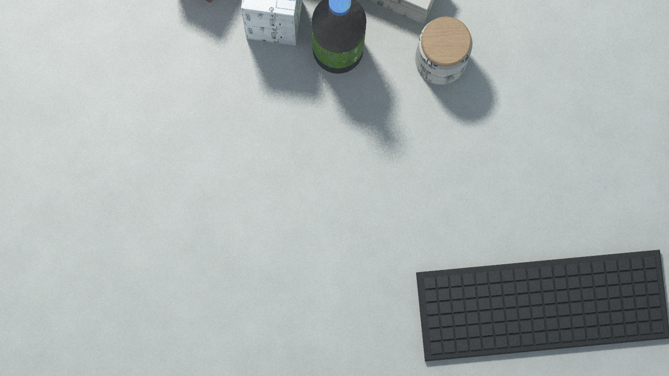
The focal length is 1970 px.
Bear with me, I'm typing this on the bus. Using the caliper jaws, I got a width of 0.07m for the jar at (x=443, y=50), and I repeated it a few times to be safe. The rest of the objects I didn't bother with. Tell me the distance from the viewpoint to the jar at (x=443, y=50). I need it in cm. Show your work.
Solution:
True size ≈ 7.0 cm, as given
Endpoints: (418, 44), (469, 56)
Size in pixels = sqrt((469 - 418)^2 + (56 - 44)^2) = 52 px
Distance from the camera = focal length * true size / size in pixels = 1970 * 7.0 / 52 = 265.2 cm
